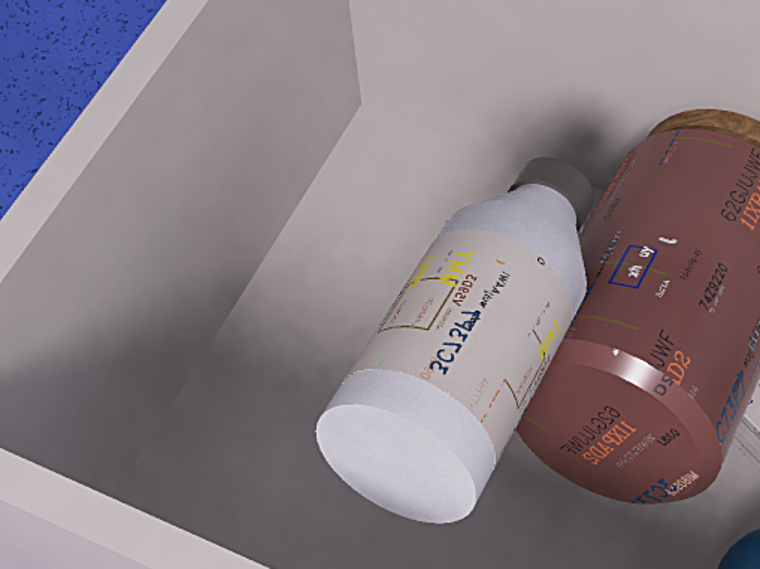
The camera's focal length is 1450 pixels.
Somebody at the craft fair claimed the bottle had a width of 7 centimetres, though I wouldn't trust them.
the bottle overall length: 14 centimetres
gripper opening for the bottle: 5 centimetres
